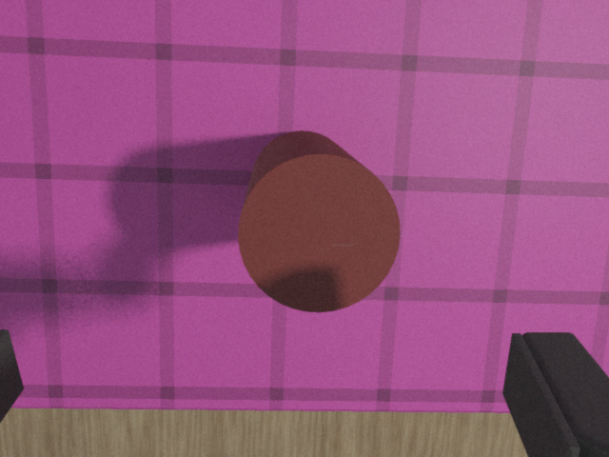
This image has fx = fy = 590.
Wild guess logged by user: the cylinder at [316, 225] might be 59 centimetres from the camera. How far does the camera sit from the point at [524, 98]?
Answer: 20.9 centimetres.
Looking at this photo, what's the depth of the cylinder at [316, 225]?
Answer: 13.1 centimetres.
